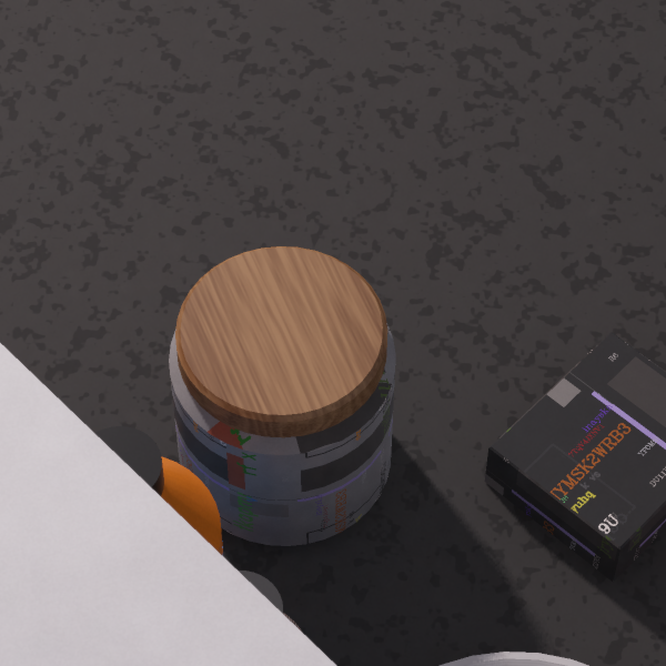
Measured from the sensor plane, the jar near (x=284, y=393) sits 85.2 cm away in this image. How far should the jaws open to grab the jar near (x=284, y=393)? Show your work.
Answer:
Depth ≈ 85.2 cm, as given
Edge pixels: (172, 396), (393, 396)
Span in pixels = 393 − 172 = 221 px
Focal length ≈ 2190 px
Actual span = depth × span in pixels / focal length = 85.2 × 221 / 2190 = 8.6 cm
